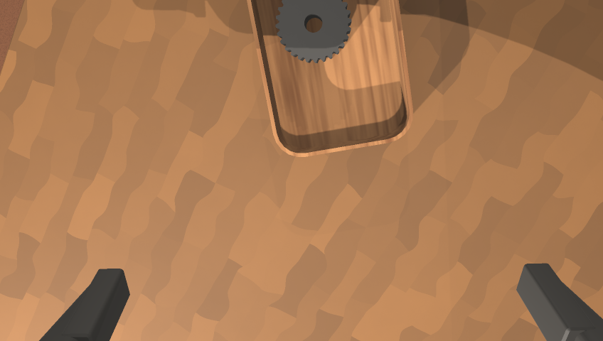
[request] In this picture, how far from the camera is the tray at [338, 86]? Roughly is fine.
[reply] 32 cm
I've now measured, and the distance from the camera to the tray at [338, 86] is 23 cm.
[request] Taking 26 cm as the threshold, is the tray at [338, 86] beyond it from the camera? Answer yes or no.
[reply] No
